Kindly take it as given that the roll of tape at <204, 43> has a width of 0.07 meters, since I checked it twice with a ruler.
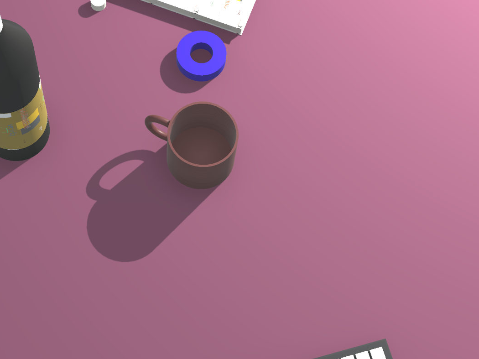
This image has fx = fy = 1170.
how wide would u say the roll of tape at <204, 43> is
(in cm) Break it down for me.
Real span ≈ 7.0 cm, as given
There's nothing to calculate: the width is 7.0 cm.
